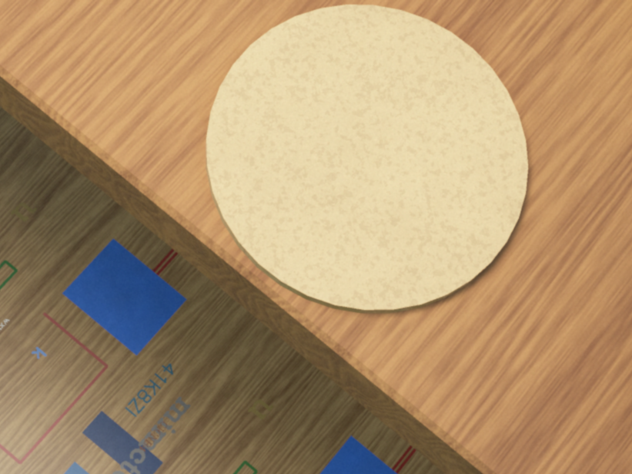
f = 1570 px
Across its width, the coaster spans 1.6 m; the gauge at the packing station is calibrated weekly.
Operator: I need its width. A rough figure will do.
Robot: That 1.6 m doesn't fit this picture. I'd estimate 0.1 m.
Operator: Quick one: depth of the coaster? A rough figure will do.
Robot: ~0.46 m.
